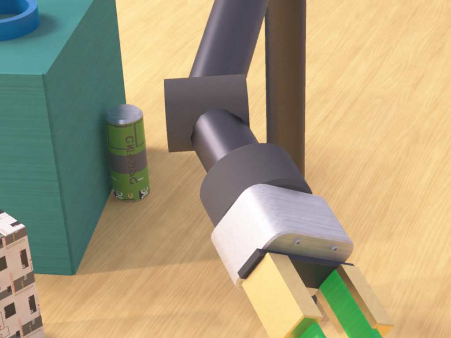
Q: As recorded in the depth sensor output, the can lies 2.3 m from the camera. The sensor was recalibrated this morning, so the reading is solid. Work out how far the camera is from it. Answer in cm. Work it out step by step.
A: Depth = 230.0 cm, as given
So the depth is 230.0 cm.
